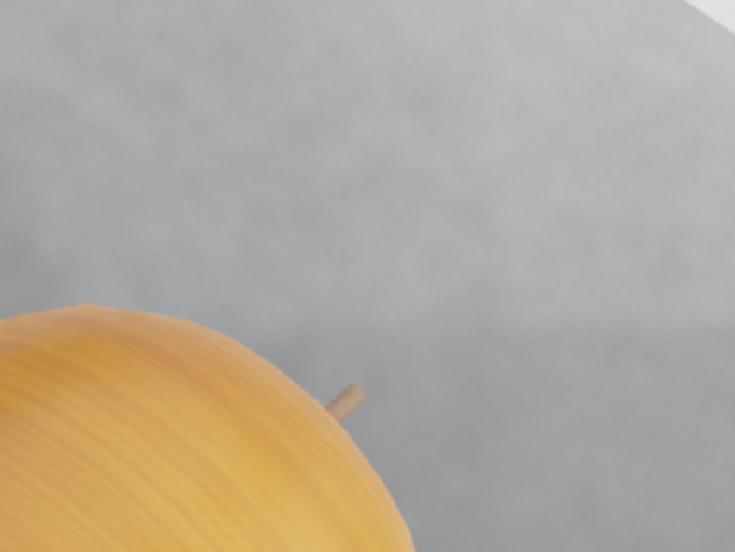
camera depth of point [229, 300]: 0.71 metres
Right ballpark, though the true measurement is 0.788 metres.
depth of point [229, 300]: 0.788 metres
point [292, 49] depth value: 0.729 metres
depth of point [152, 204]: 0.786 metres
